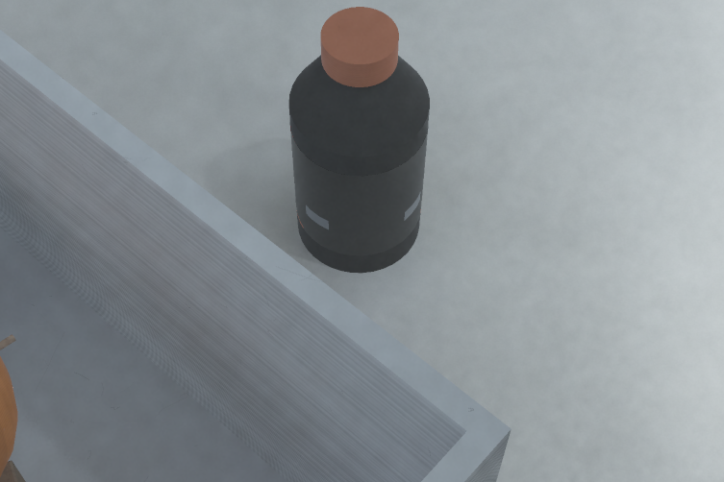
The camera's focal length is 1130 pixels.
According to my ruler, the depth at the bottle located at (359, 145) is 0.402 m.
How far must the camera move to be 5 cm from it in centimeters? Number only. 35.2
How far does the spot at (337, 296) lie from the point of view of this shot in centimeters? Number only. 28.5
